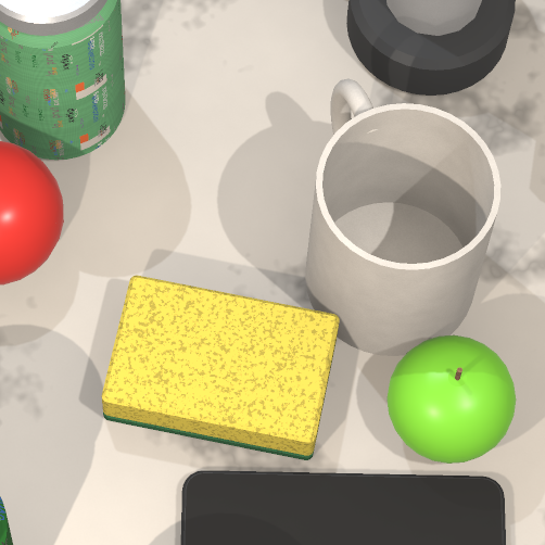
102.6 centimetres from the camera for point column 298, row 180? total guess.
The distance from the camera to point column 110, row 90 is 115.2 centimetres.
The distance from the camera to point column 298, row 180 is 119.5 centimetres.
